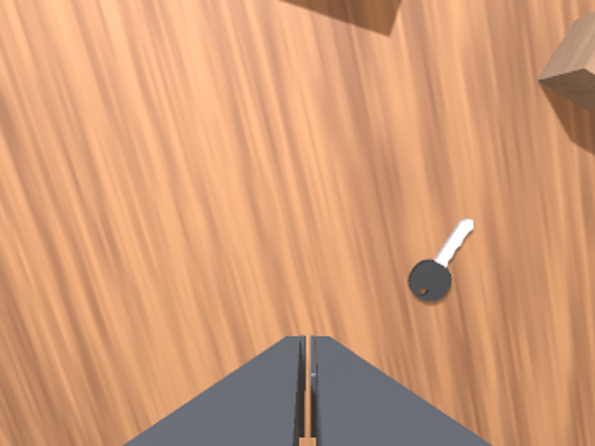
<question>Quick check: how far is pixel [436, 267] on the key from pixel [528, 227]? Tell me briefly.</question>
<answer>It comes to 4.5 centimeters.</answer>
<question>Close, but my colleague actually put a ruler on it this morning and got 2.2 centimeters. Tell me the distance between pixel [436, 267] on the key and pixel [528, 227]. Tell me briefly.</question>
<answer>It's 2.2 centimeters, as stated.</answer>
